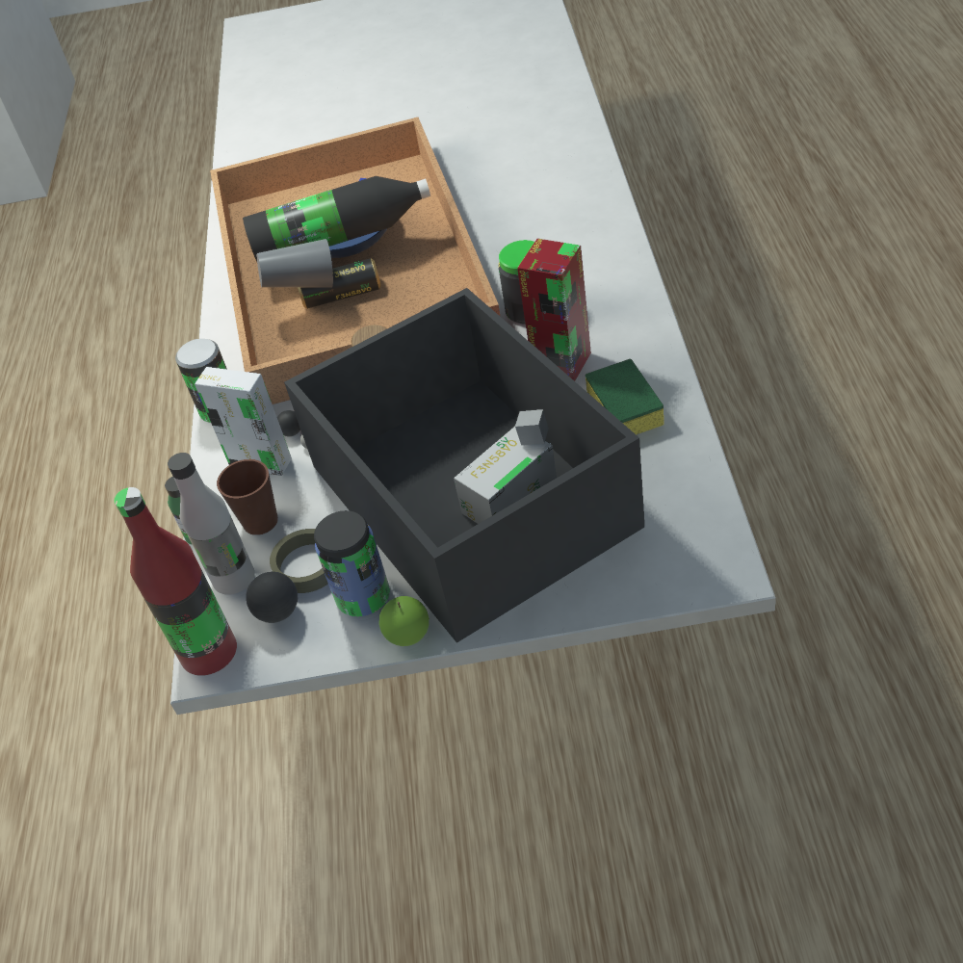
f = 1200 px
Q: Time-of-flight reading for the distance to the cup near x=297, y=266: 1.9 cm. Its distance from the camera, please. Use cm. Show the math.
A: 1.9 cm can't be right, so I'll go by the picture.
True size ~ 6.4 cm
Edges: (292, 246), (297, 286)
Size in the image = sqrt((297 - 292)**2 + (286 - 246)**2) = 40 px
Distance from the camera = focal length * true size / size in the image = 1200 * 6.4 / 40 = 192.0 cm
